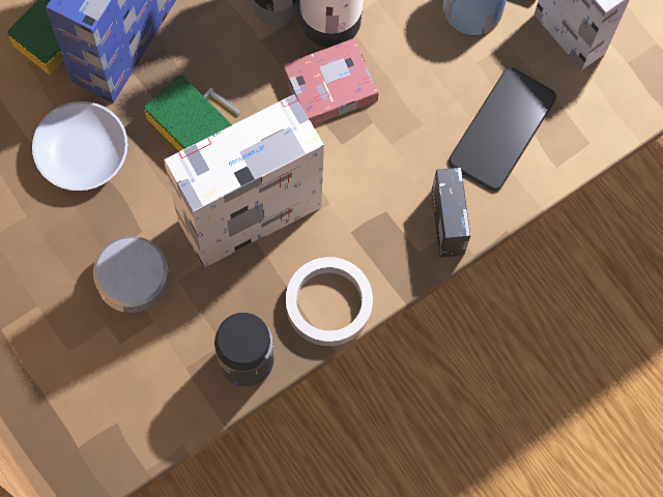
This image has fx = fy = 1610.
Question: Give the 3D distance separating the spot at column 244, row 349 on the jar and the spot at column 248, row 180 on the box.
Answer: roughly 0.19 meters

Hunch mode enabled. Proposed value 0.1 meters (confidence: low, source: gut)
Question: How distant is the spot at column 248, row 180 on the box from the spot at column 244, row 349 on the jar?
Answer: roughly 0.19 meters

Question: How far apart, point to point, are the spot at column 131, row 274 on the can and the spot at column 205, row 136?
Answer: roughly 0.19 meters

